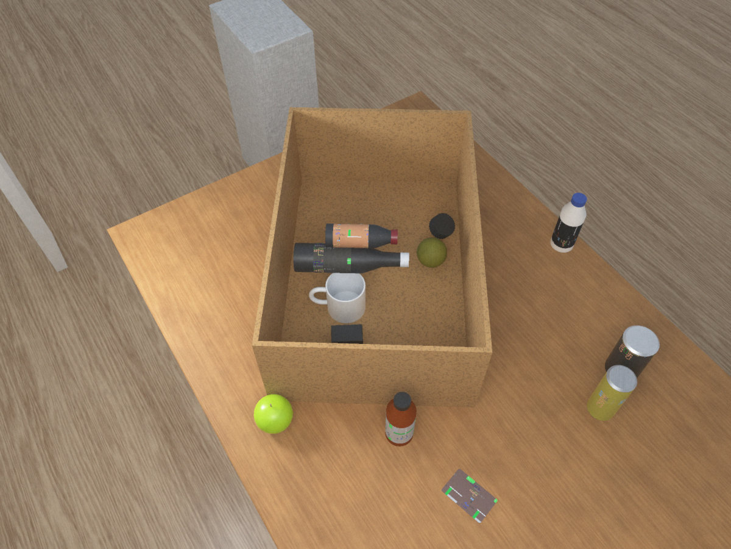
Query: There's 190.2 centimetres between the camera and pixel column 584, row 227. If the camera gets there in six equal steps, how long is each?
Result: 31.7 centimetres
